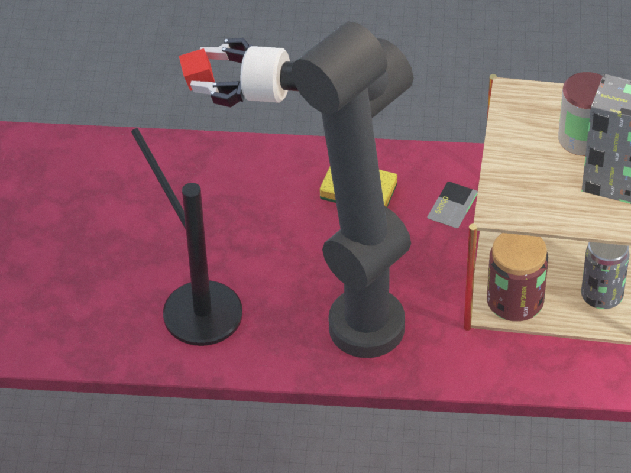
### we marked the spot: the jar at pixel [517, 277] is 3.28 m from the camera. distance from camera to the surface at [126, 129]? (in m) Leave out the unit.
3.64

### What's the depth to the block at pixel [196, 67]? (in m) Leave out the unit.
3.24

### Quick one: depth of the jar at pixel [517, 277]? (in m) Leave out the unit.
3.28

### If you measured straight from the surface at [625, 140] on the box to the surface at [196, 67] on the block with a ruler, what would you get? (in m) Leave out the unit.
0.64

